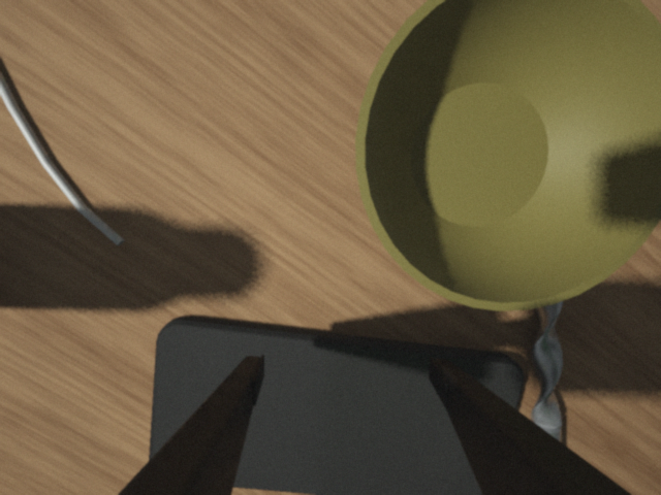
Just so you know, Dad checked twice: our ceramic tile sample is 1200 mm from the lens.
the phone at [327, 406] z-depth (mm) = 155
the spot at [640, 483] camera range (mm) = 178
